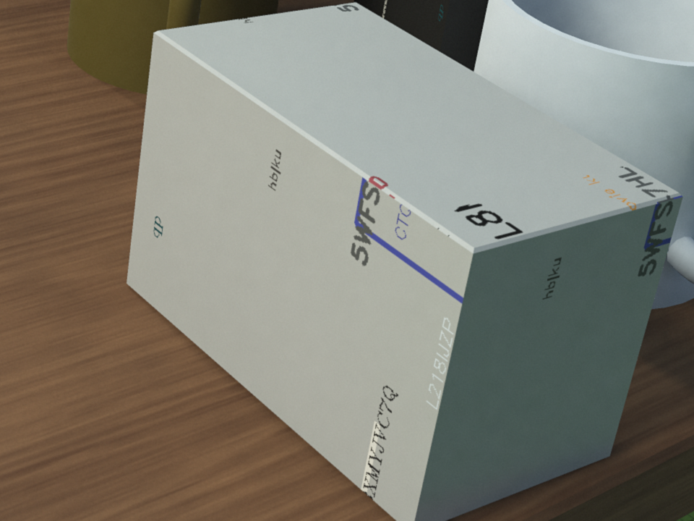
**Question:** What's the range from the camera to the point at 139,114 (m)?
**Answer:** 0.578m

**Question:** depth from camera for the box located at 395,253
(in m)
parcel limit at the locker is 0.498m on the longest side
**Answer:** 0.384m

